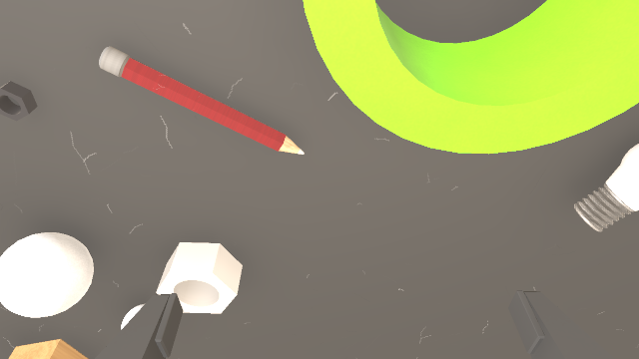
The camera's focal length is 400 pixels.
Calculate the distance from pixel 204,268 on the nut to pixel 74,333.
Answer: roughly 15.2 cm
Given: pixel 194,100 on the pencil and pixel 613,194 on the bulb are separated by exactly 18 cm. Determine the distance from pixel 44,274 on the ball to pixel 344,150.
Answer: Straight line: 15 cm.
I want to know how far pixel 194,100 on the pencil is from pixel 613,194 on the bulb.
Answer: It's 18 cm, as stated.
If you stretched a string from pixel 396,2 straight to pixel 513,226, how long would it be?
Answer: It comes to 13.5 cm.
